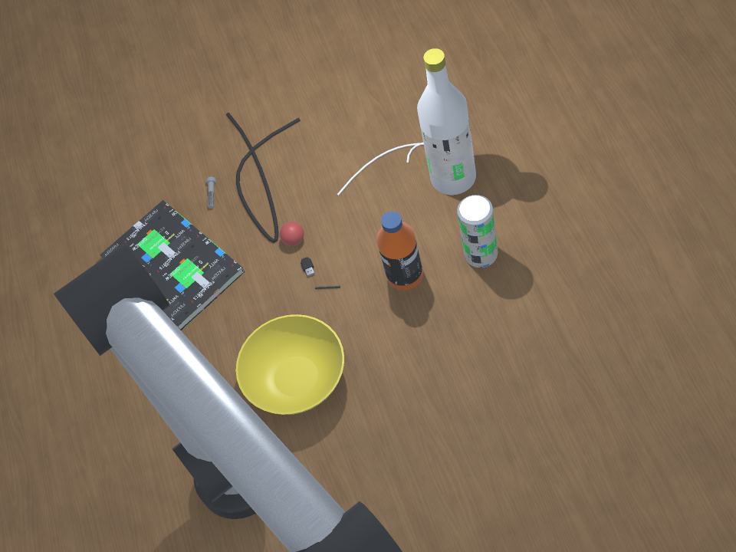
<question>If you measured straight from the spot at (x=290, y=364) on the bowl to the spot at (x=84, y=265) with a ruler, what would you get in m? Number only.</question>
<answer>0.42</answer>
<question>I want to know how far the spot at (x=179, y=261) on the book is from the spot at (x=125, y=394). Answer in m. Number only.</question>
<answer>0.24</answer>
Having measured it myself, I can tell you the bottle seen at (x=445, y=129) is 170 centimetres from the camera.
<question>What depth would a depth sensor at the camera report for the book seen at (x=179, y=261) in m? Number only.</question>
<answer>1.84</answer>
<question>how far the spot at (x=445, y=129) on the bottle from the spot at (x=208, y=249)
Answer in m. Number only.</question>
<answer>0.42</answer>
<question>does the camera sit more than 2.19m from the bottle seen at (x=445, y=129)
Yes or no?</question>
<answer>no</answer>
